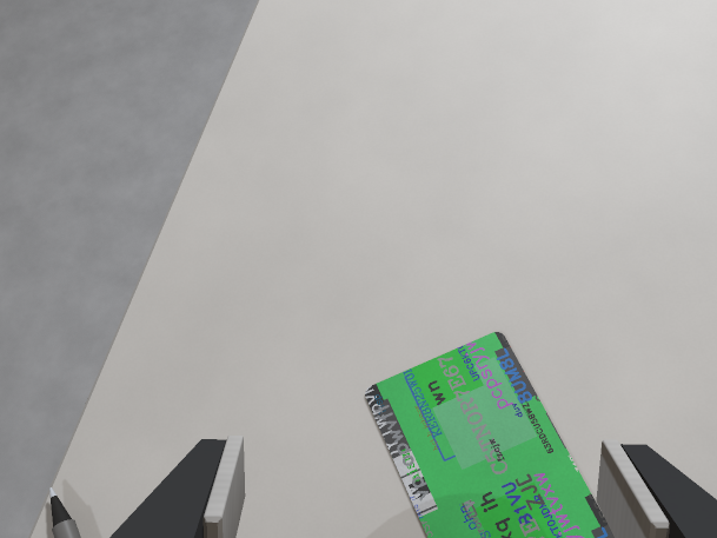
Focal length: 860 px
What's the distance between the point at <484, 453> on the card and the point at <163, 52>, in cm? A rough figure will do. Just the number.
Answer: 119
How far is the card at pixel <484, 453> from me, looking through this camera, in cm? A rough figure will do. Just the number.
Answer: 29
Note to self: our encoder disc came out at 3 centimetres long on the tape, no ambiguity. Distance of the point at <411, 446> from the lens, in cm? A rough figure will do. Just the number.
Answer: 29
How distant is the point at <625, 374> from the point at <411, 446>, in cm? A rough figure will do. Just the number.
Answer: 8
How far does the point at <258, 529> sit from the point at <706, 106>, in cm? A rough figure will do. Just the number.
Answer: 23
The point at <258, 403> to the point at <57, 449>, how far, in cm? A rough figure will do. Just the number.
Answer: 86
